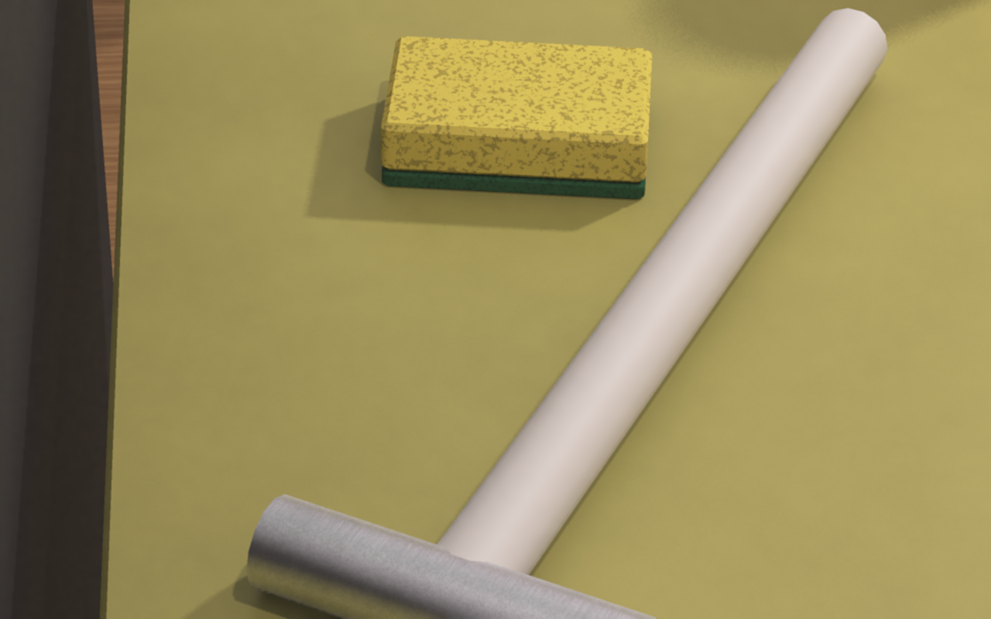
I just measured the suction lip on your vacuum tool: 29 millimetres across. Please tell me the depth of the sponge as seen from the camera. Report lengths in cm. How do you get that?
Real span ≈ 8.5 cm
Opposite edges: (384, 110), (648, 124)
Span in the image = sqrt((648 - 384)^2 + (124 - 110)^2) = 264 px
Focal length ≈ 3030 px
Depth = focal length * real span / span in the image = 3030 * 8.5 / 264 = 97.6 cm
